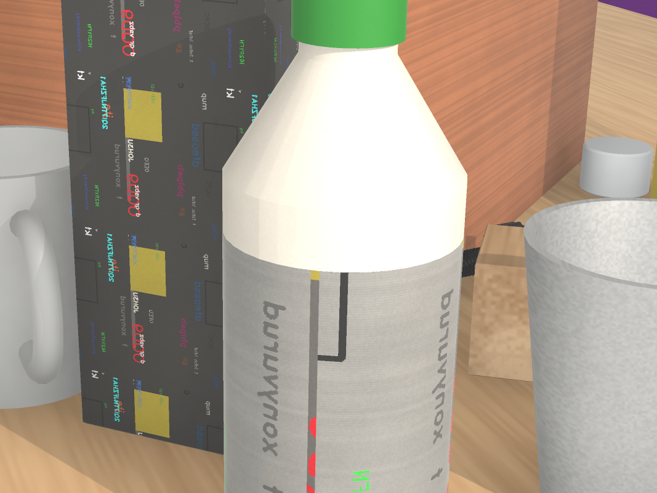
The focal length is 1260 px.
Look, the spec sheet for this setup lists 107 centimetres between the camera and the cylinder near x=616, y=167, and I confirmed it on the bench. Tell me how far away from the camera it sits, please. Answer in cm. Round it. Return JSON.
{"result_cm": 107}

